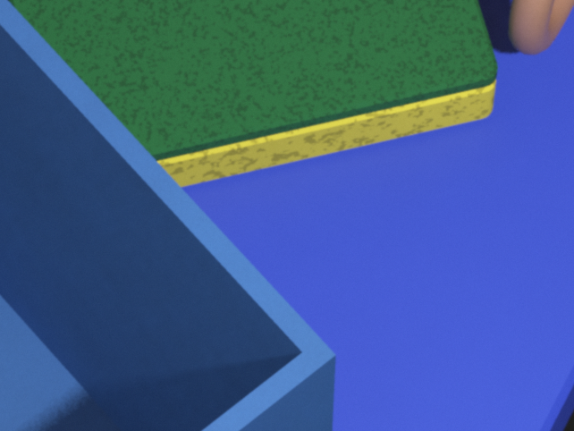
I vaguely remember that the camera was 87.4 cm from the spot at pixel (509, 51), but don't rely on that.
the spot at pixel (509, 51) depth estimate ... 102 cm
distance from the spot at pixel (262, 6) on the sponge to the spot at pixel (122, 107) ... 4.5 cm
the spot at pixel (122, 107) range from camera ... 98.5 cm
